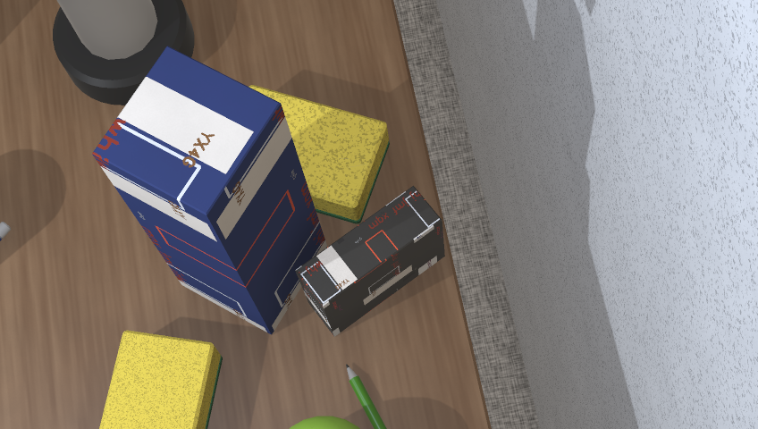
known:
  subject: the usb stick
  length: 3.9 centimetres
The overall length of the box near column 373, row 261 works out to 9.9 centimetres.
